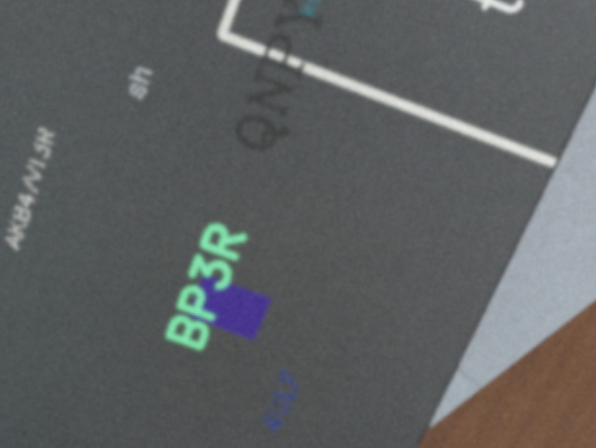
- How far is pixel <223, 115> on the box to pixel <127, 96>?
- Approx. 13 mm.
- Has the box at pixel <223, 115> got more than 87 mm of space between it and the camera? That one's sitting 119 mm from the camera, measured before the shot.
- Yes.
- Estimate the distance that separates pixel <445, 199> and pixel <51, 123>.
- Approx. 54 mm.
